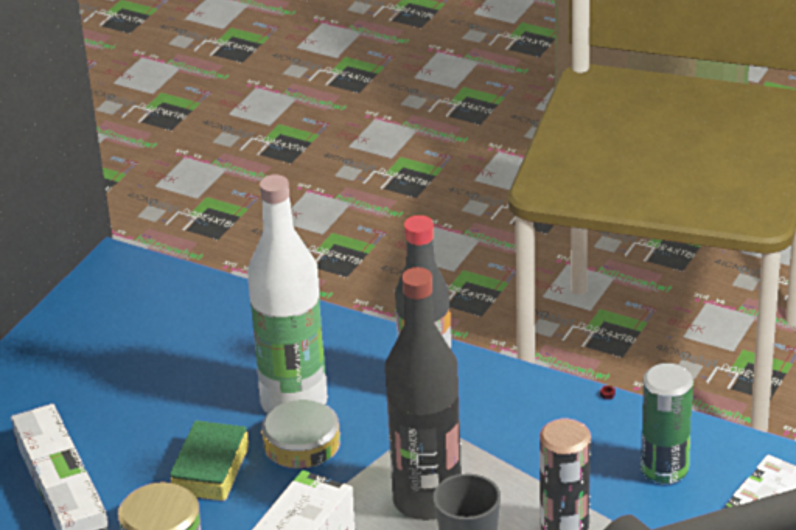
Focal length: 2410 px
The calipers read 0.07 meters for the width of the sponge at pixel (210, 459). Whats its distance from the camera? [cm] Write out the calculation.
Actual span ~ 7.0 cm (your figure)
Opposite edges: (183, 444), (237, 469)
Span in pixels = sqrt((237 - 183)**2 + (469 - 444)**2) = 60 px
Depth = focal length * actual span / span in pixels = 2410 * 7.0 / 60 = 281.2 cm
